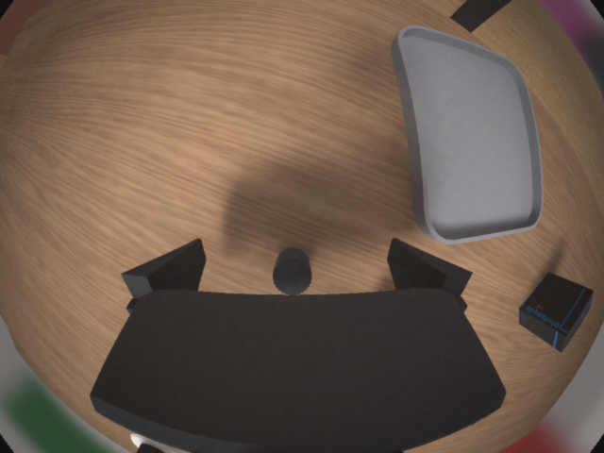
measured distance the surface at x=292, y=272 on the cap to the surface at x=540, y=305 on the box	25.1 centimeters
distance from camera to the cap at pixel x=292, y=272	11.1 centimeters
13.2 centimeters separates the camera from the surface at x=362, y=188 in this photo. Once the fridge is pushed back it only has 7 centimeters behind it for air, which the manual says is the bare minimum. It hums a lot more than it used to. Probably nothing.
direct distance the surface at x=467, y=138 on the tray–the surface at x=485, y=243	8.4 centimeters
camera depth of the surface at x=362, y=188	13.2 centimeters
